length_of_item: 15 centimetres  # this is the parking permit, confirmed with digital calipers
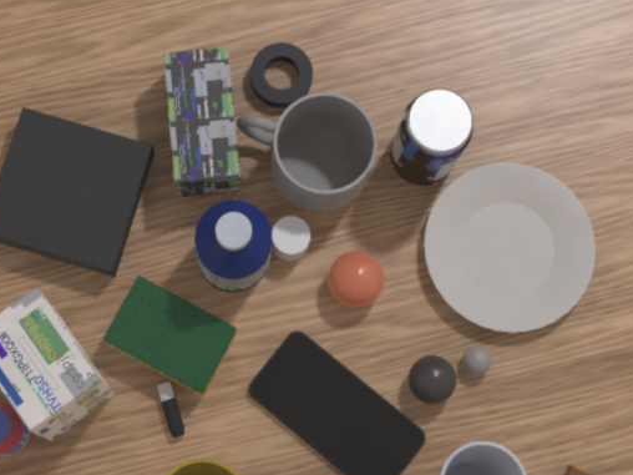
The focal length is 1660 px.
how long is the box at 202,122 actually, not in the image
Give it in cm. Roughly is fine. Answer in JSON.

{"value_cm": 13}

